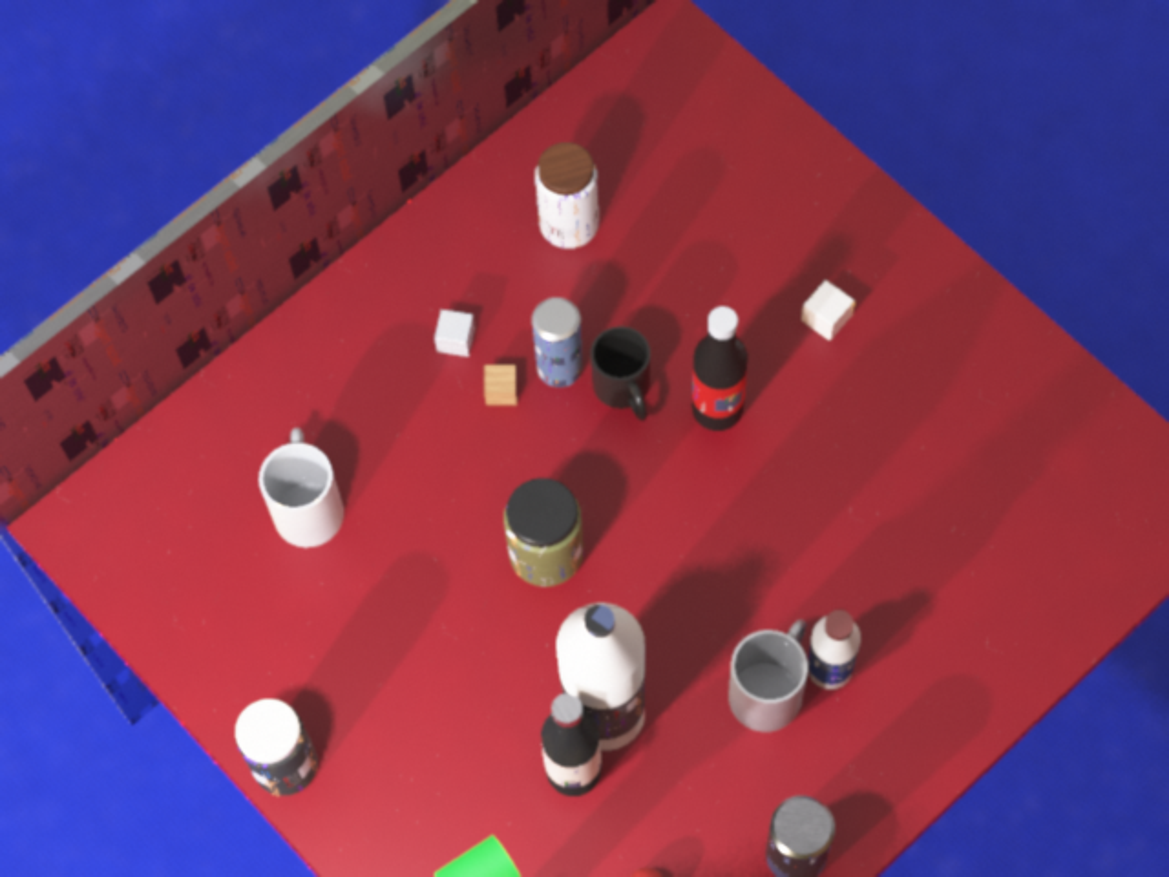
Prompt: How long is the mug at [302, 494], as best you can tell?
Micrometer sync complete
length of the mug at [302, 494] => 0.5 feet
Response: 0.5 feet

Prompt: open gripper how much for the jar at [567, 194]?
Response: 0.3 feet

